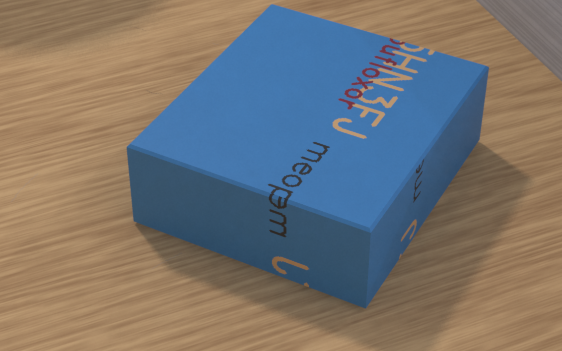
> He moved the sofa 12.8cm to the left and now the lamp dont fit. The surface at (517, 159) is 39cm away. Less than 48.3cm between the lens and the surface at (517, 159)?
yep
